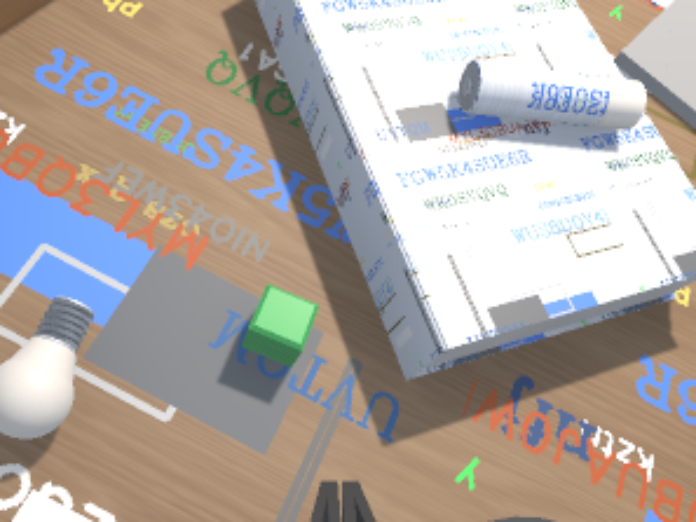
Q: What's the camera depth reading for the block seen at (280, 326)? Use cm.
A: approximately 20.9 cm
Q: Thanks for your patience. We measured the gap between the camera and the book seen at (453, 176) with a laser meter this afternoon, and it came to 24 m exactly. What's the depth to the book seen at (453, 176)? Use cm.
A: About 23.5 cm, going by the photo. Is 24 m a typo?
